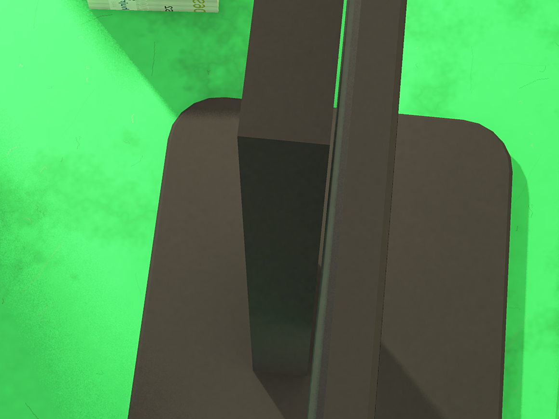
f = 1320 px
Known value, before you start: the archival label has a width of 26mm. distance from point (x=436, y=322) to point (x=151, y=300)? Taking depth into account, point (x=436, y=322) and point (x=151, y=300) are 134mm apart.
